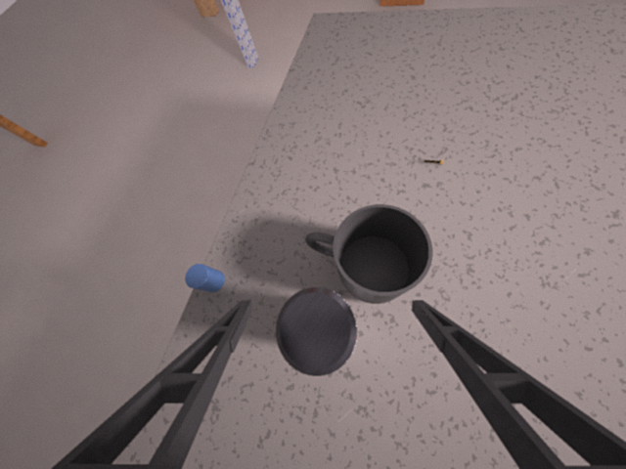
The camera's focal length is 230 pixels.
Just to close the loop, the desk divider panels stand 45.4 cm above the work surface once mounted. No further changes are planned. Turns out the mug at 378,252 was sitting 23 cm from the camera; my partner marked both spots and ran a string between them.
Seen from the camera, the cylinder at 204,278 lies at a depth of 21.9 cm.
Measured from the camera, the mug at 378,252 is 23 cm away.
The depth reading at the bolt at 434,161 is 25.6 cm.
